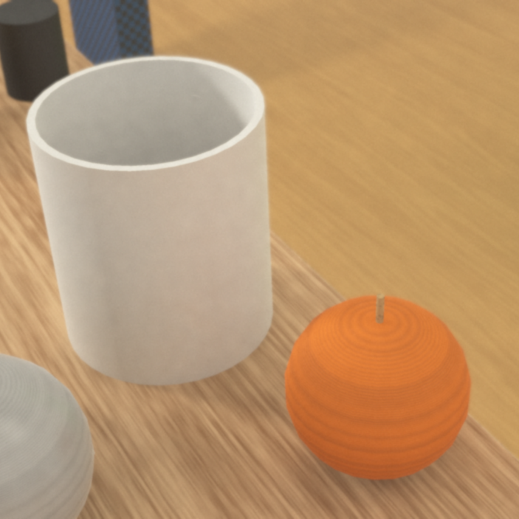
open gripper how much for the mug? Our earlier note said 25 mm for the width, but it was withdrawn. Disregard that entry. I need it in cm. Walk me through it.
Depth ≈ 37.0 cm
Endpoints: (46, 225), (268, 216)
Size in the image = √((268 − 46)² + (225 − 216)²) = 222 px
Focal length ≈ 1020 px
Actual size = depth × size in the image ÷ focal length = 37.0 × 222 ÷ 1020 = 8.1 cm
